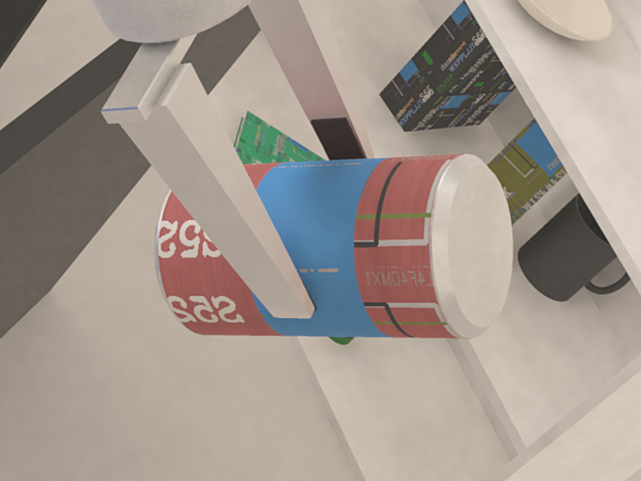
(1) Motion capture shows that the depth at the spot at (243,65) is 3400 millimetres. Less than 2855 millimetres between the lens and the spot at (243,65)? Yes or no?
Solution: No.
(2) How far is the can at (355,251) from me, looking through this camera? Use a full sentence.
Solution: The can at (355,251) has a depth from the camera of 795 millimetres.
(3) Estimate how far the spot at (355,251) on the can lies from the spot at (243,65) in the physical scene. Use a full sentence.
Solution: The Euclidean distance from the spot at (355,251) on the can to the spot at (243,65) measures 2637 millimetres.
